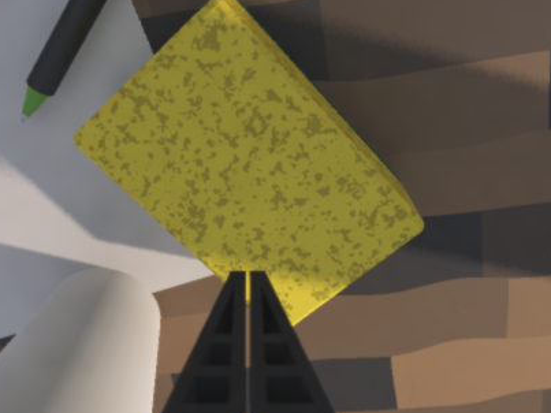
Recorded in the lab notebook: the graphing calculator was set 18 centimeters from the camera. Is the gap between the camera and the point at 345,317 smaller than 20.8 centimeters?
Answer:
No.
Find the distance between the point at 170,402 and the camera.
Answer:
About 9.2 centimeters.
